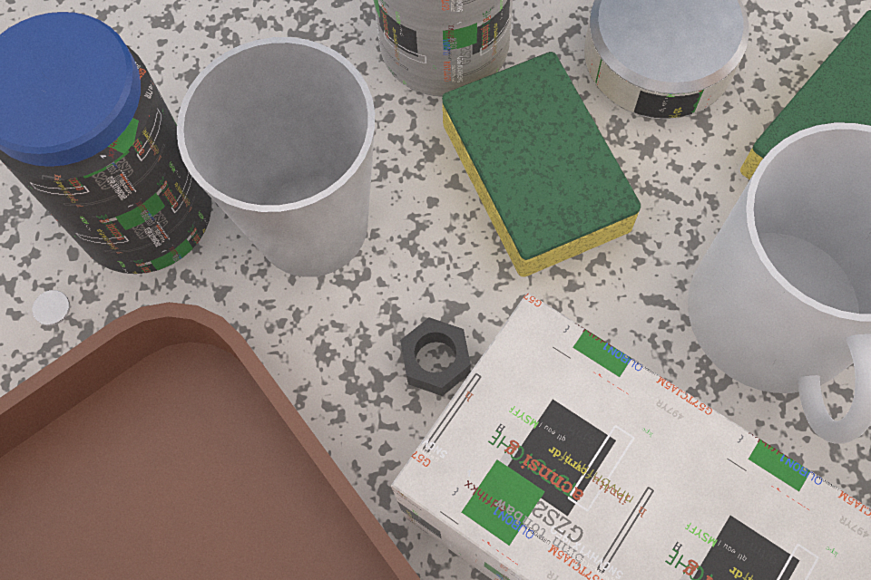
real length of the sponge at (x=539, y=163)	106 mm
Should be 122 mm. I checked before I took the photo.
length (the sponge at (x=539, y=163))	122 mm
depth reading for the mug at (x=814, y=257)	599 mm
